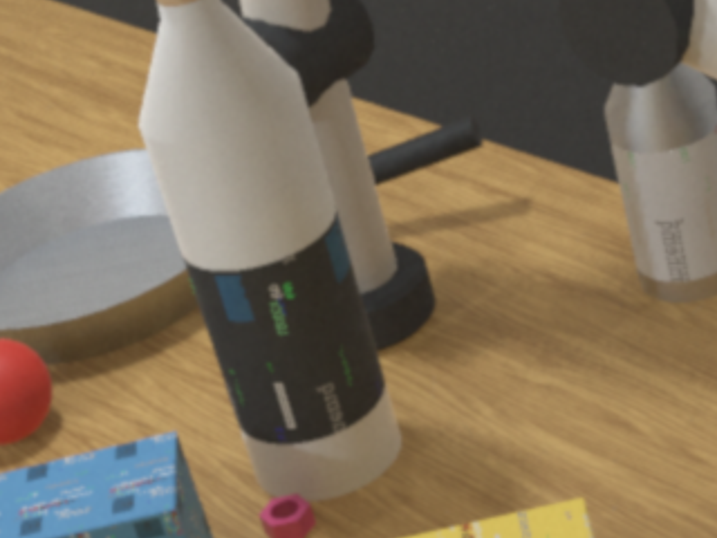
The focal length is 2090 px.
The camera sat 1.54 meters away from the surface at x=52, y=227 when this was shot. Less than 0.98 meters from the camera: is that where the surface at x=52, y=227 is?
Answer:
no
